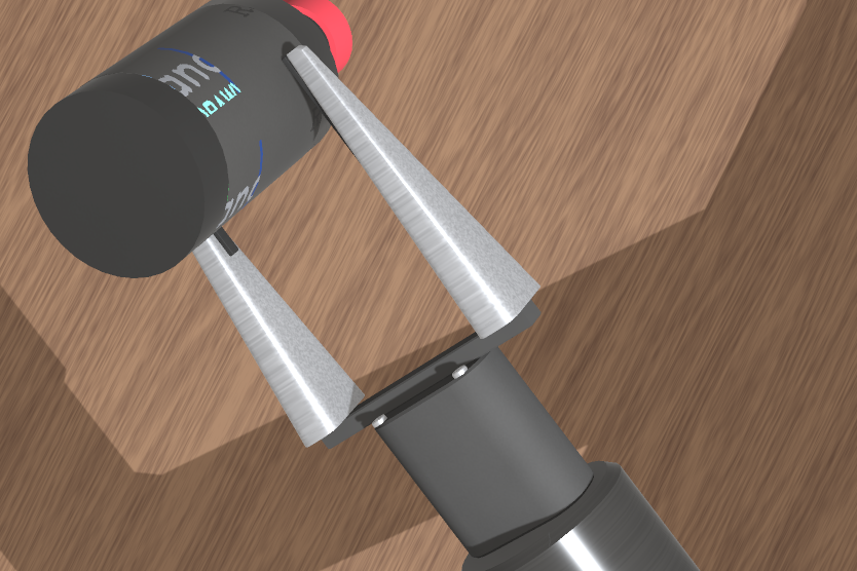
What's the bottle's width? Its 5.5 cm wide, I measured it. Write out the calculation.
Physical size: about 5.5 cm (given)
No estimate is needed, so the answer is 5.5 cm.
